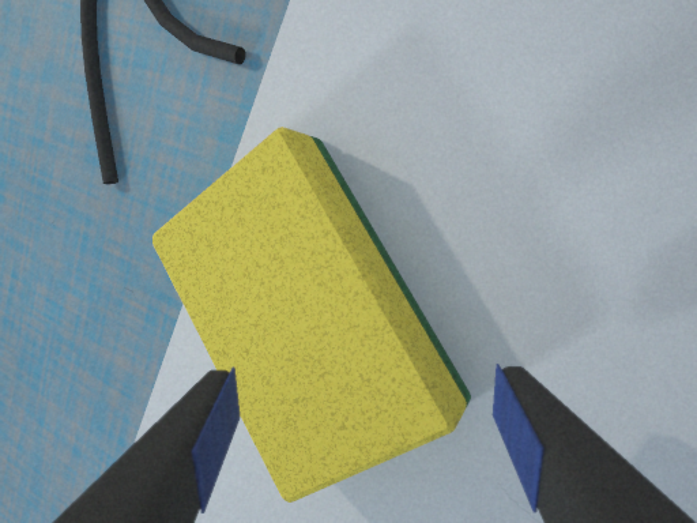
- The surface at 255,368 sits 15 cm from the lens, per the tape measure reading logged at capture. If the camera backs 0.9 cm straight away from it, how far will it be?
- 15.9 cm
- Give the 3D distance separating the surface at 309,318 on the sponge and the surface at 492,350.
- 5.4 cm
